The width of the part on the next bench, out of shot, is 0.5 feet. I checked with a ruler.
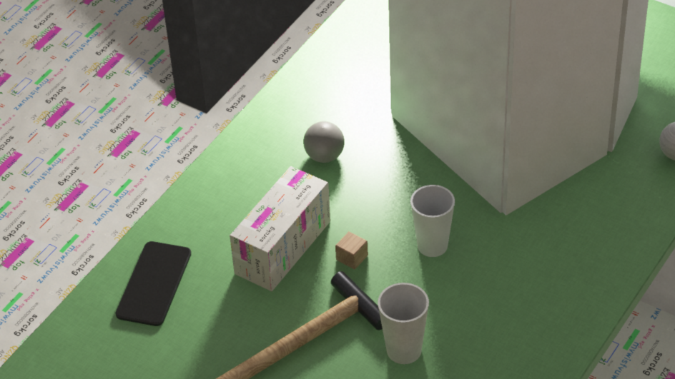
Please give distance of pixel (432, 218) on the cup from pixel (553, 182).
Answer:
0.9 feet
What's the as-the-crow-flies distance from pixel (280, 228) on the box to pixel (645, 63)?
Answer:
2.4 feet
